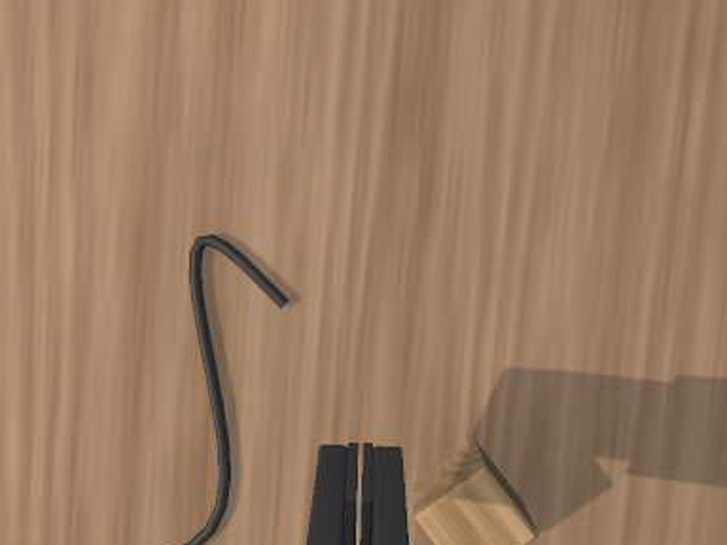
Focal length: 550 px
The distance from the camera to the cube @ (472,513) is 5.6 inches.
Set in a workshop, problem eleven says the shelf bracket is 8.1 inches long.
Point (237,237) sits 6.7 inches from the camera.
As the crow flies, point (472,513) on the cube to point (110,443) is 4.5 inches.
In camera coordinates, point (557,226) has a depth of 6.4 inches.
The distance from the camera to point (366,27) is 6.6 inches.
